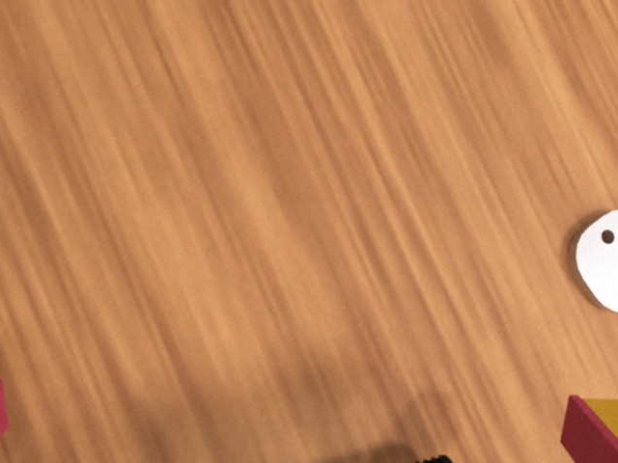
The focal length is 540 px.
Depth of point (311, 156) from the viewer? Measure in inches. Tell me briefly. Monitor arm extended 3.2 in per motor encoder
The depth is 5.5 in.
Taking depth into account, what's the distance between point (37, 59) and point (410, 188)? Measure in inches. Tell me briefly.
I'd say 3.9 in.
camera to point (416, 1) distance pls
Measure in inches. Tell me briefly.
About 5.9 in from the camera.
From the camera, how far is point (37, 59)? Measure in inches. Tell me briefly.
Its depth is about 5.2 in.
